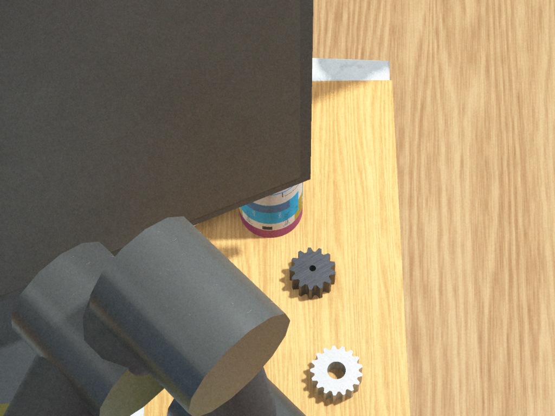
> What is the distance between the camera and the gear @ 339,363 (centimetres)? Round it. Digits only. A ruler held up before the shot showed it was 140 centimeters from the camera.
140
